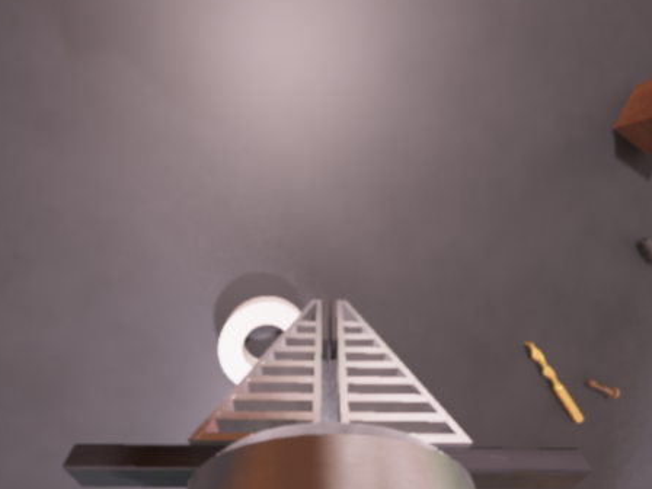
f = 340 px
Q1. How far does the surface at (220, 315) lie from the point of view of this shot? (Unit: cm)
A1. 23.4 centimeters

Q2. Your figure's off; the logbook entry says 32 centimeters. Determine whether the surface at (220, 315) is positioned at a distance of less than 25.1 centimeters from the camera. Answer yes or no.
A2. no

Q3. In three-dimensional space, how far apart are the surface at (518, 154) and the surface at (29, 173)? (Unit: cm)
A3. 45.9 centimeters

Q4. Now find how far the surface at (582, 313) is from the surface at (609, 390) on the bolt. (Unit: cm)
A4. 9.7 centimeters

